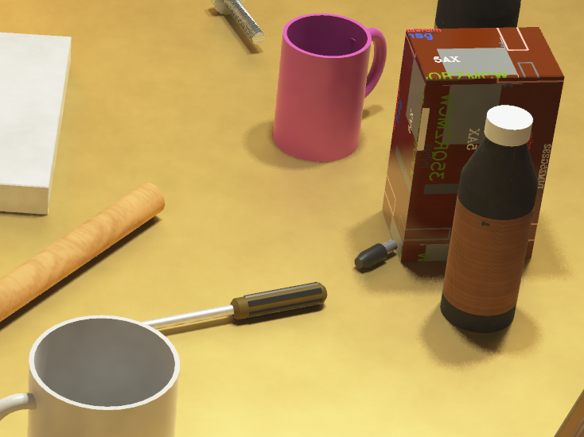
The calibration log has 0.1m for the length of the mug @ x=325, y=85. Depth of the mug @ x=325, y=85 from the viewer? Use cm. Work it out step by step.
Actual span ≈ 10.0 cm (your figure)
Endpoints: (323, 161), (337, 15)
Apparent span = √((337 − 323)² + (161 − 15)²) = 147 px
Focal length ≈ 2220 px
Distance = focal length × actual span ÷ apparent span = 2220 × 10.0 ÷ 147 = 151.0 cm
